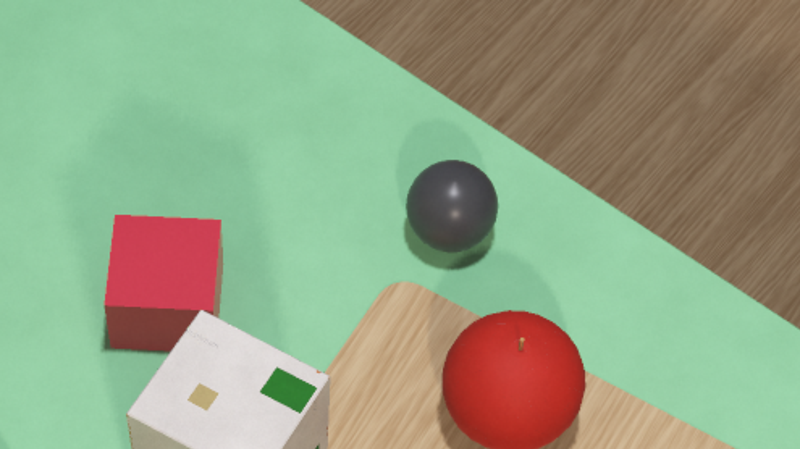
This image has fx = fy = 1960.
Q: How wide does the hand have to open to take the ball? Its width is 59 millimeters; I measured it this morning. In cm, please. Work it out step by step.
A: True size ≈ 5.9 cm (your figure)
So the width is 5.9 cm.
